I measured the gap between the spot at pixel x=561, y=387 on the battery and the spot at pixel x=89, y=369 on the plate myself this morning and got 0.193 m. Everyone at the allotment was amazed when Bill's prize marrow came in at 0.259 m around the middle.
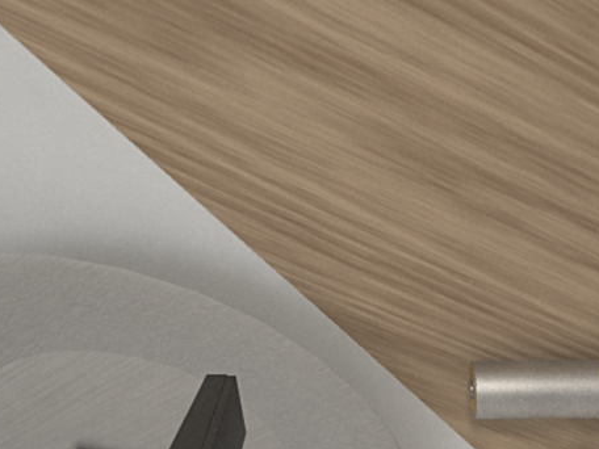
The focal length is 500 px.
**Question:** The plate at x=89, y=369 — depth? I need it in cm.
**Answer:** Approx. 22.5 cm

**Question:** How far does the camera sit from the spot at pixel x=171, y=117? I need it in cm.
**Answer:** Approx. 16.6 cm

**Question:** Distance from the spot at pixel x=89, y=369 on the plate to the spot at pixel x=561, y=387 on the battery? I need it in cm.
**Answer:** 19.3 cm

